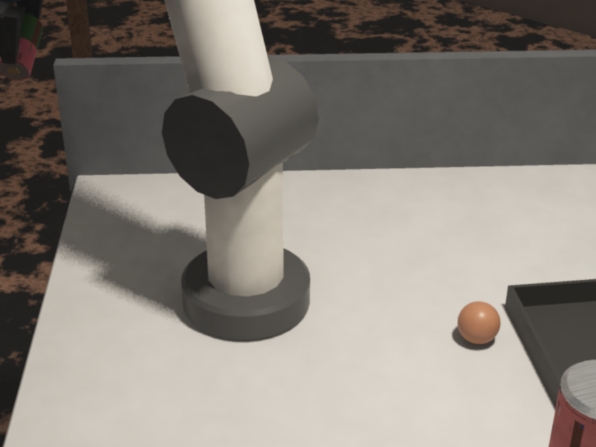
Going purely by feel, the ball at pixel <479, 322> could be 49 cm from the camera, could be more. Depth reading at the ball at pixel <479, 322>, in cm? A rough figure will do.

92

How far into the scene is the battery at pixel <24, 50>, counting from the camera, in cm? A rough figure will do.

101

